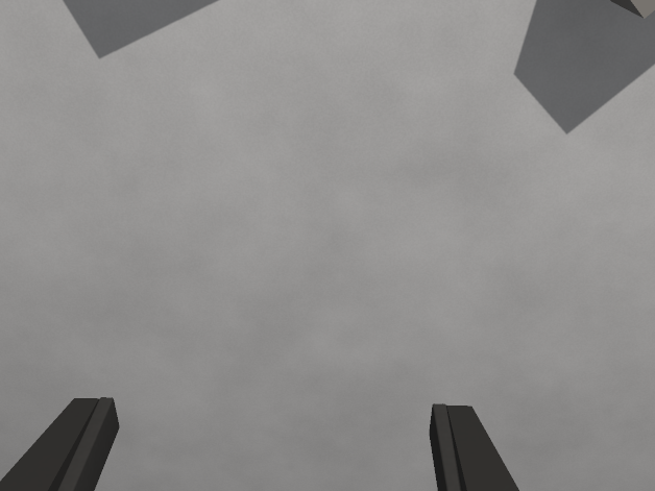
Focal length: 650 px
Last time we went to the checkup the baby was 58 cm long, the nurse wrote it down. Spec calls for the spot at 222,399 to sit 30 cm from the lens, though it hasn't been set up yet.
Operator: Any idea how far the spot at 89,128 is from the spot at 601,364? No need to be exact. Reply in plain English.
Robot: I get 24 cm.
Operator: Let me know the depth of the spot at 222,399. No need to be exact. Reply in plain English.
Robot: 32 cm, roughly.
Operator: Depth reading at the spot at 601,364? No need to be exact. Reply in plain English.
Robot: Around 30 cm.
